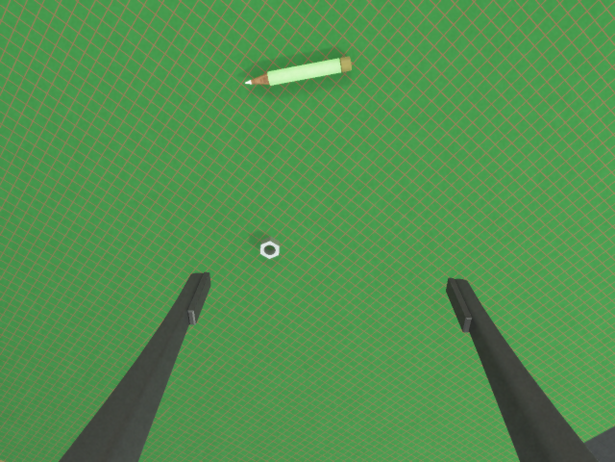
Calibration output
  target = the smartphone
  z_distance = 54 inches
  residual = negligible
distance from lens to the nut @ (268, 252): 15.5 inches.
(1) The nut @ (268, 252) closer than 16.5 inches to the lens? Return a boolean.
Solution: true
